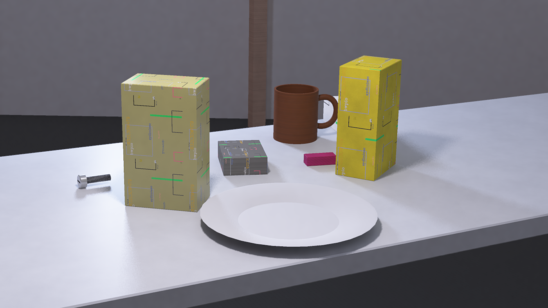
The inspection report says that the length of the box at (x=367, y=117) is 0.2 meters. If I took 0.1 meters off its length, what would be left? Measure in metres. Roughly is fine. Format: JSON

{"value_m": 0.1}

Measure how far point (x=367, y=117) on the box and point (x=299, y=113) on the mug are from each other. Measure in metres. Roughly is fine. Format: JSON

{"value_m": 0.2}

